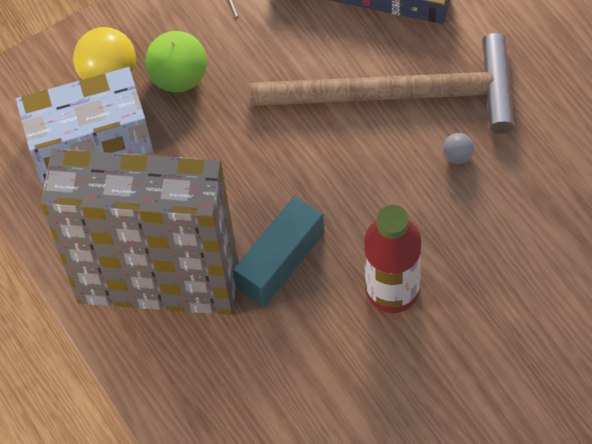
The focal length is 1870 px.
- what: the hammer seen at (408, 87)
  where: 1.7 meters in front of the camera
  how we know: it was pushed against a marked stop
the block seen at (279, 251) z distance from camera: 1.61 meters
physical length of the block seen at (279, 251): 0.09 meters
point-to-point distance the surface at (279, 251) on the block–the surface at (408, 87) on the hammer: 0.21 meters
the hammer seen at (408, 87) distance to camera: 1.7 meters
